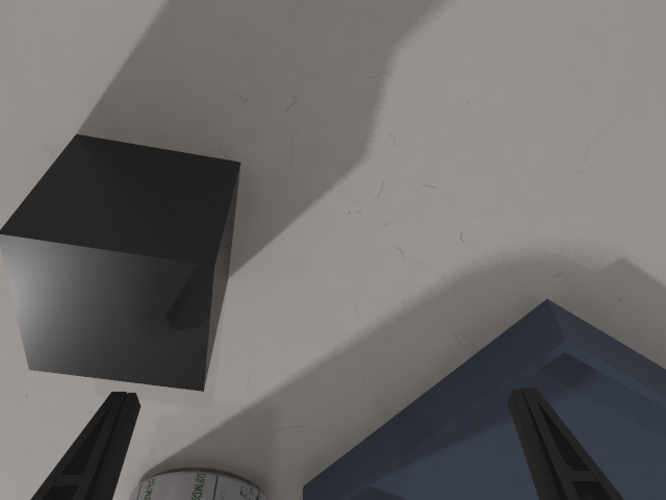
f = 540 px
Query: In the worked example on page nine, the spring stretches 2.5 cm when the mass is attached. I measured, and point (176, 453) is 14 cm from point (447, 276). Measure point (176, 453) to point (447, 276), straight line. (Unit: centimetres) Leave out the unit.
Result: 14
